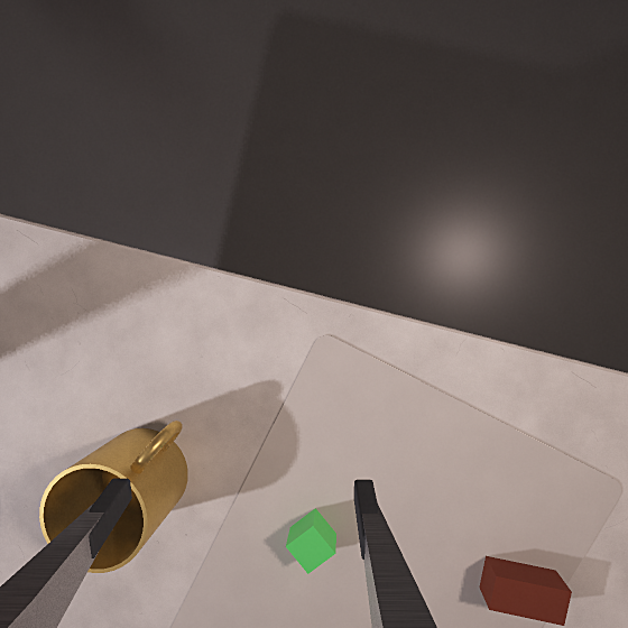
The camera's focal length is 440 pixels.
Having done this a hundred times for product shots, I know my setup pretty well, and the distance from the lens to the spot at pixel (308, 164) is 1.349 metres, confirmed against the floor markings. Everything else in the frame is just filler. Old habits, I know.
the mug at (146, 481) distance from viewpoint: 0.419 metres.
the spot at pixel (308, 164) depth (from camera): 1.349 metres.
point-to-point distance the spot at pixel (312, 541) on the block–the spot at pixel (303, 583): 0.083 metres.
